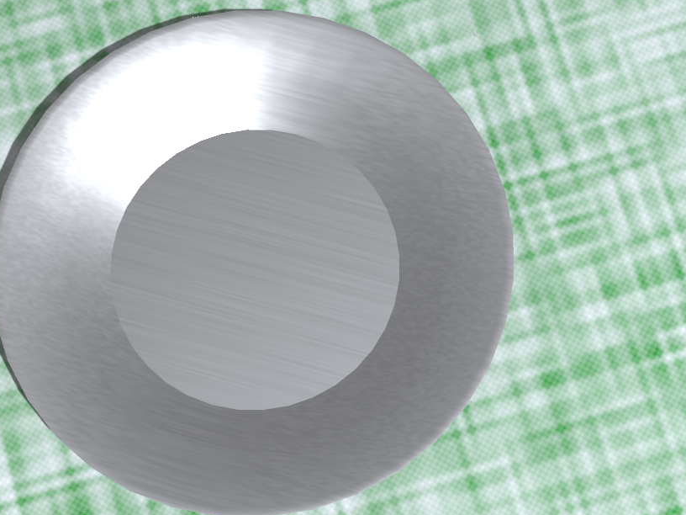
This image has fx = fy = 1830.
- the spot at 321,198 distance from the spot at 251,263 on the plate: 3.4 centimetres
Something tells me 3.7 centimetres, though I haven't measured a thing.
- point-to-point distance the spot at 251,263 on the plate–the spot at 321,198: 3.4 centimetres
